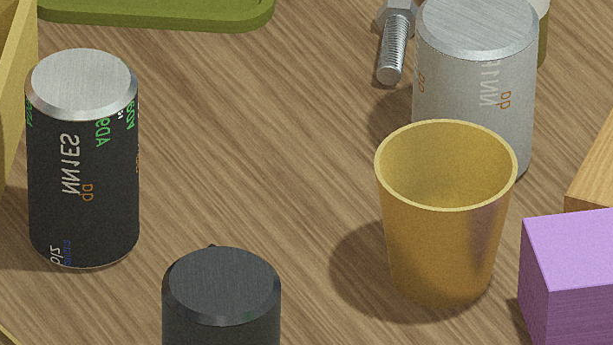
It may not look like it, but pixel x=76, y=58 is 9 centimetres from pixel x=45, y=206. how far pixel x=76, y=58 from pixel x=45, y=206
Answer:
9 centimetres.
